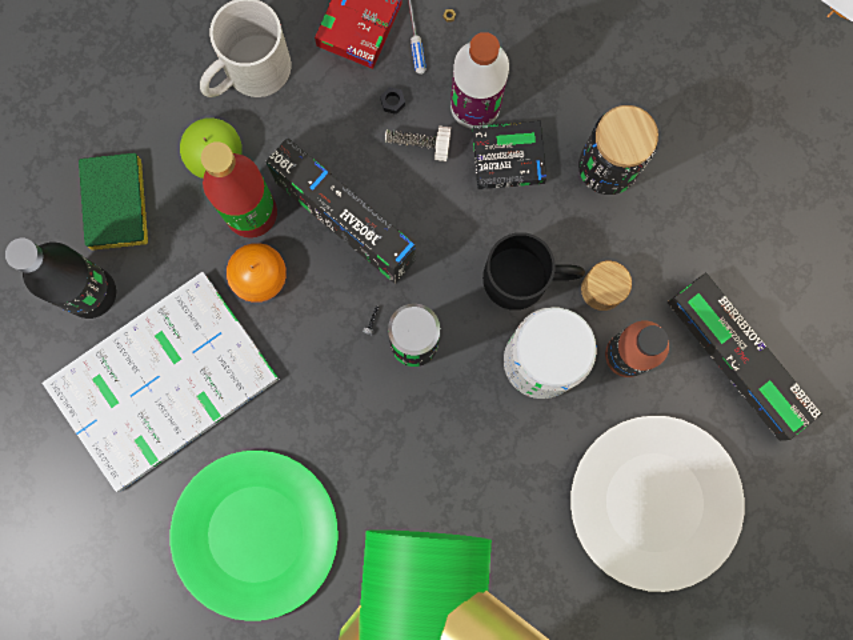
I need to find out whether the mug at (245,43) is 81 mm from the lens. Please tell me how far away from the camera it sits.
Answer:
1357 mm from the camera.
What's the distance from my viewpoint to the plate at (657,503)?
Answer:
Roughly 1291 mm from the viewpoint.
